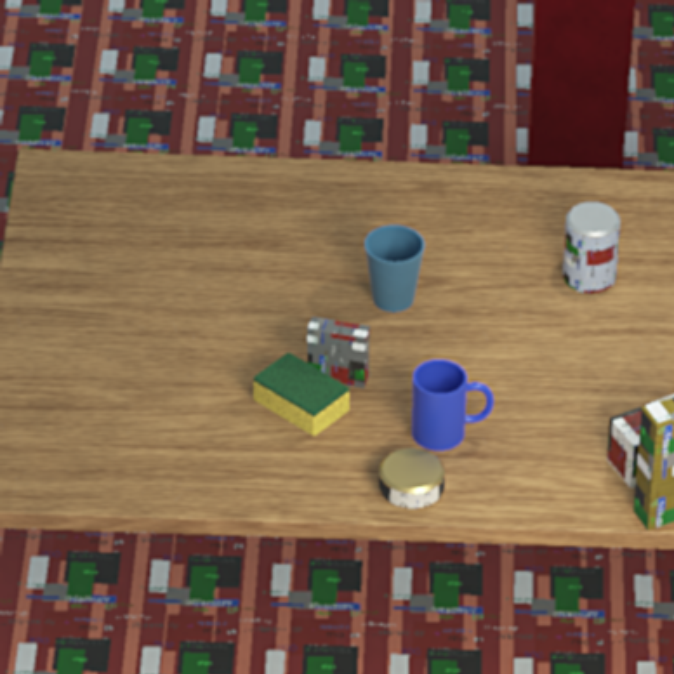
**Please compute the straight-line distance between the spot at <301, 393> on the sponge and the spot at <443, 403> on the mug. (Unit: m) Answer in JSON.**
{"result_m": 0.2}

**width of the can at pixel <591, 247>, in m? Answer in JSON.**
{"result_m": 0.07}

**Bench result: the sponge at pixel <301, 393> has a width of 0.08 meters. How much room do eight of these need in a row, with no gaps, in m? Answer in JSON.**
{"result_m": 0.64}

